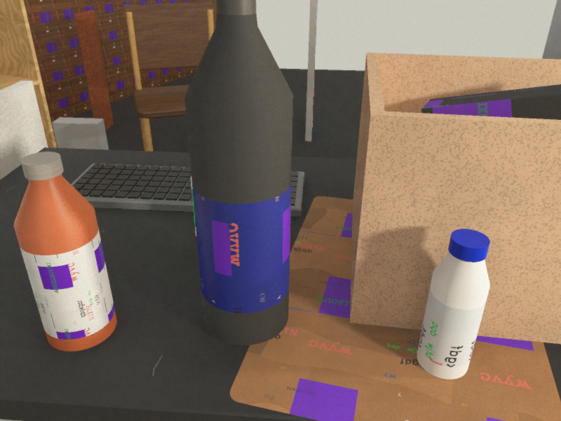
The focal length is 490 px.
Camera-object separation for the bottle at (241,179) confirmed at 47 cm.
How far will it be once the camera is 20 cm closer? Going by the figure you gave, it's 27 cm.
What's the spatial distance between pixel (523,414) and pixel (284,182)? As the crow flies, pixel (523,414) to pixel (284,182) is 33.7 cm.
